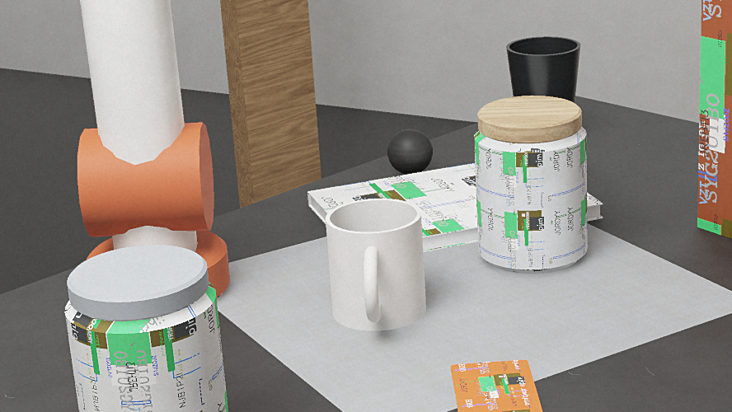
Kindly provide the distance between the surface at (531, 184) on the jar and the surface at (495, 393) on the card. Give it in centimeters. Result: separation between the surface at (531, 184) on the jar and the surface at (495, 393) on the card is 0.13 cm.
It looks closer to 20.9 cm, so I'd double-check that 0.13 cm.
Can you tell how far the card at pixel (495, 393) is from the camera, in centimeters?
around 98.3 cm
